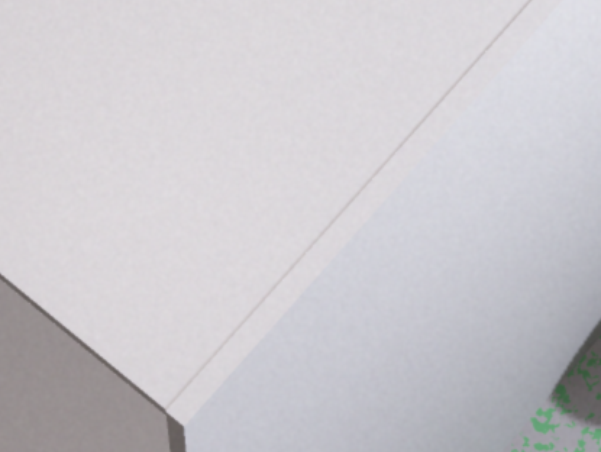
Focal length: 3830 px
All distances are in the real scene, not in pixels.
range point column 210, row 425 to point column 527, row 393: 50 cm.
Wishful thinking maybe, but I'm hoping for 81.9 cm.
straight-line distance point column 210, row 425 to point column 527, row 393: 50 cm.
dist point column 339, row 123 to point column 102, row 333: 9.5 cm.
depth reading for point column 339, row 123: 113.9 cm.
